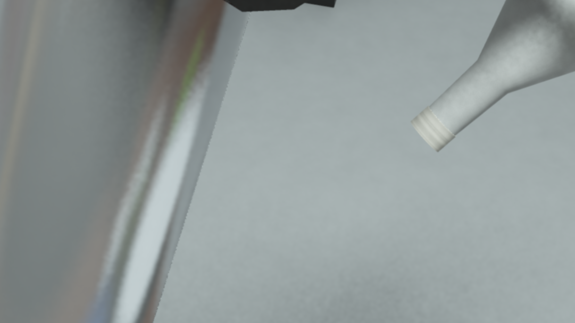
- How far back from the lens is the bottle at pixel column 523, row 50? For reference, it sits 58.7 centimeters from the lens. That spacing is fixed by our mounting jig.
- 58.7 centimeters
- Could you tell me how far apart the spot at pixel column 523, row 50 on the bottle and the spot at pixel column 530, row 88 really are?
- 152.5 centimeters
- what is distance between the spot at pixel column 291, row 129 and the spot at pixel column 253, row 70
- 21.4 centimeters
